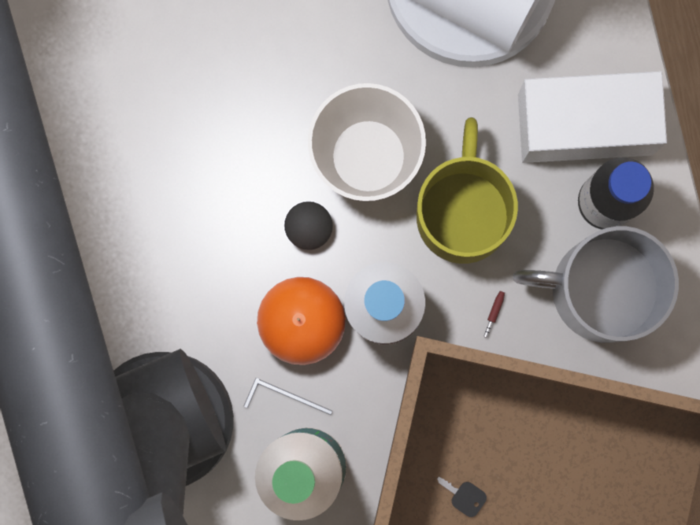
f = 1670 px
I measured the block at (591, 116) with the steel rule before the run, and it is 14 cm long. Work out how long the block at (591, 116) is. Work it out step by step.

Physical span = 14.0 cm (from the question)
So the length is 14.0 cm.
